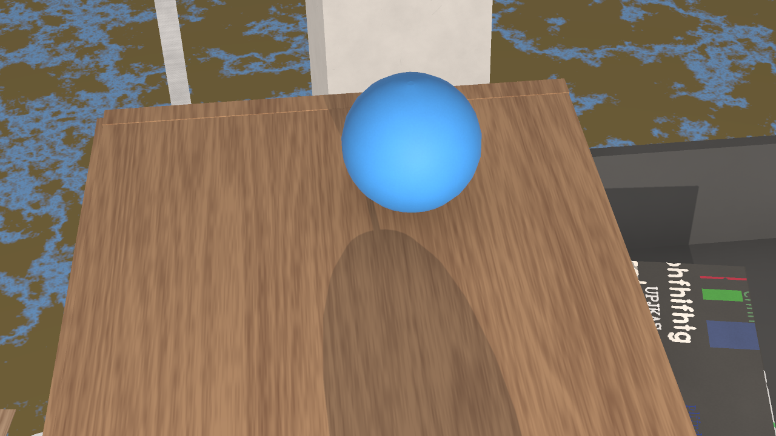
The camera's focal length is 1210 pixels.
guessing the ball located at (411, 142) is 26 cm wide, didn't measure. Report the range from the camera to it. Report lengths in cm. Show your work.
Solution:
Physical span ≈ 6.5 cm
Opposite edges: (341, 142), (481, 142)
Apparent span = 481 − 341 = 140 px
Depth = focal length × physical span ÷ apparent span = 1210 × 6.5 ÷ 140 = 56.2 cm
